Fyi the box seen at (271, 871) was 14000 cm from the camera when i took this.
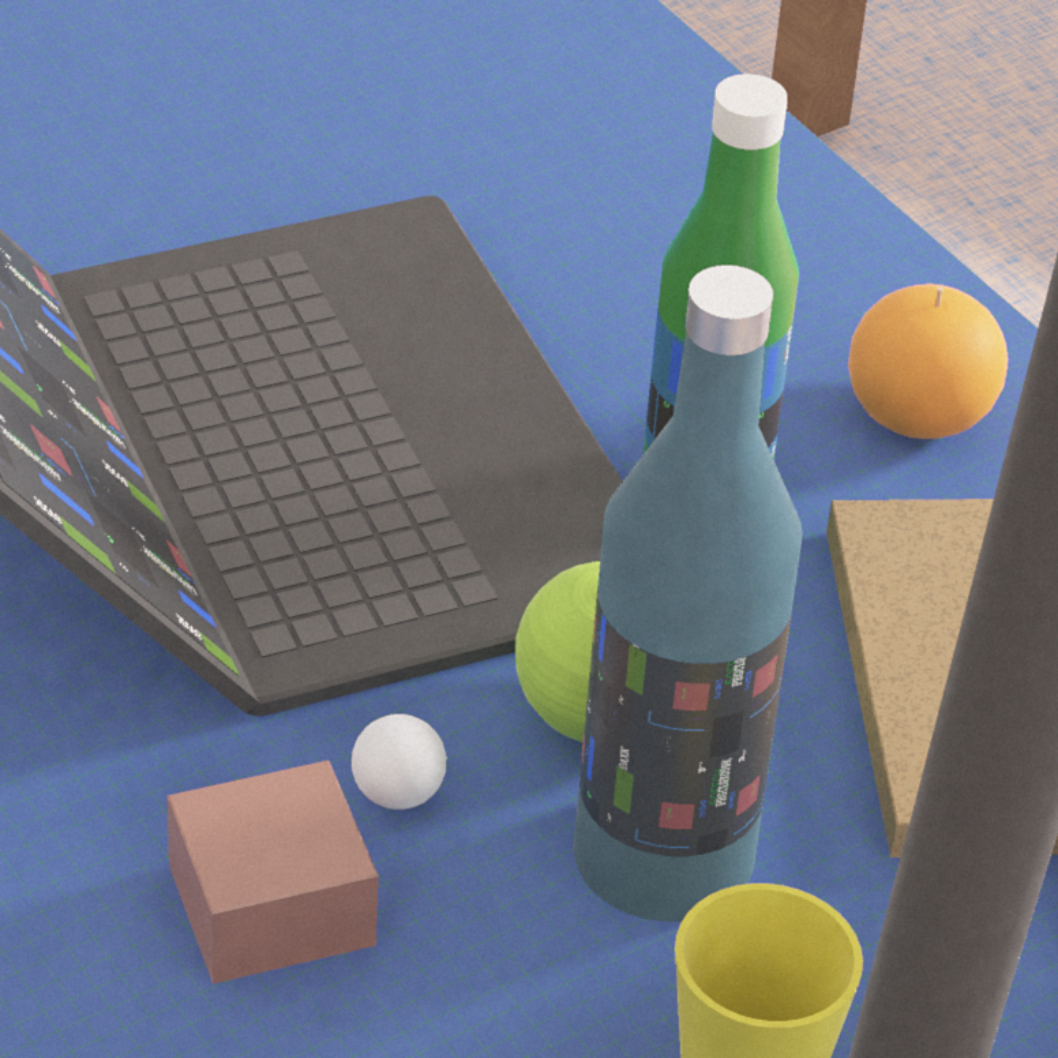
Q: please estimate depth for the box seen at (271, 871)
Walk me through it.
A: 14000 cm can't be right, so I'll go by the picture.
True size ≈ 8.0 cm
Endpoints: (178, 892), (365, 848)
Size in pixels = sqrt((365 - 178)^2 + (892 - 848)^2) = 192 px
Focal length ≈ 3450 px
Depth = focal length * true size / size in pixels = 3450 * 8.0 / 192 = 143.8 cm
